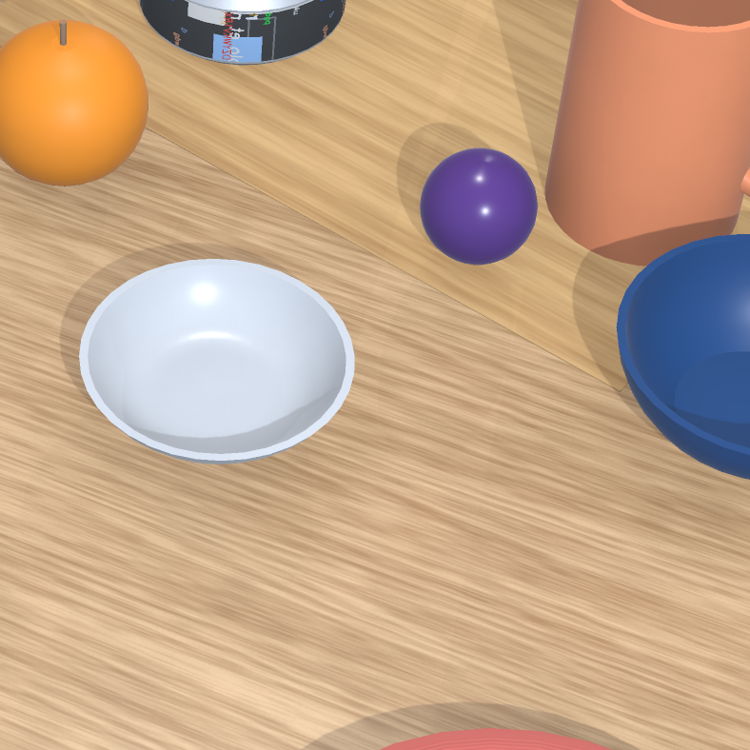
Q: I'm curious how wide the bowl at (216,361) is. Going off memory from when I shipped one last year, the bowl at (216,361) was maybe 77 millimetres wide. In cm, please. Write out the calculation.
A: Depth ≈ 85.9 cm
Opposite edges: (80, 361), (353, 361)
Size in the image = 353 - 80 = 273 px
Focal length ≈ 2480 px
Real size = depth * size in the image / focal length = 85.9 * 273 / 2480 = 9.5 cm
